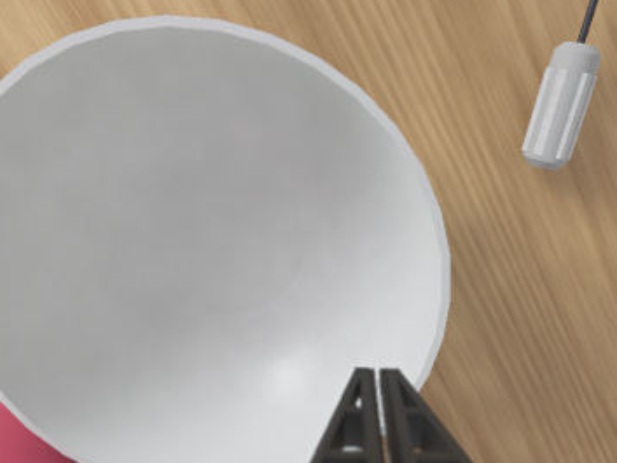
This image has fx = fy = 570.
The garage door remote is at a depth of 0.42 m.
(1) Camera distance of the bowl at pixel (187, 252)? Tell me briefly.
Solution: I'd say 0.262 m.
